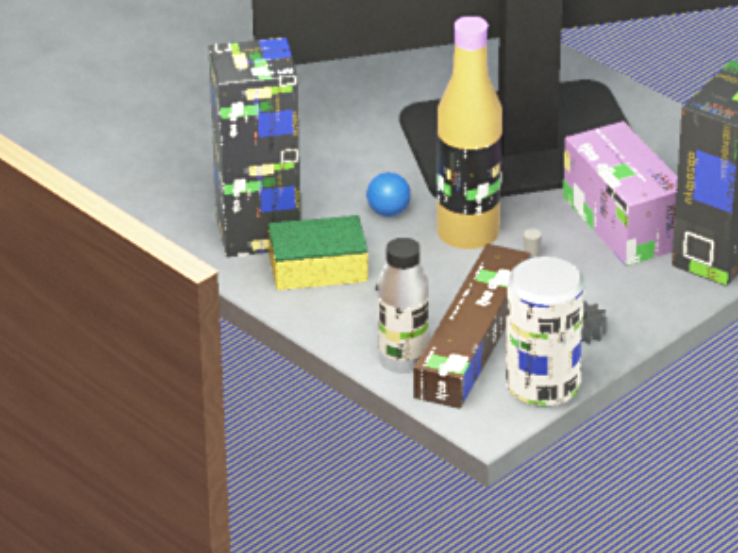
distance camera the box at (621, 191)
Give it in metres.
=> 2.85
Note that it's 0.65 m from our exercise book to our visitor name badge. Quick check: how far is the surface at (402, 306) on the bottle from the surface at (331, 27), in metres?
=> 0.33
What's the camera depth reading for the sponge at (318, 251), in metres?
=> 2.84
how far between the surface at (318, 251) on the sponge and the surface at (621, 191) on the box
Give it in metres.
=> 0.29
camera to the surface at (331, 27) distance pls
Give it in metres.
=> 2.9
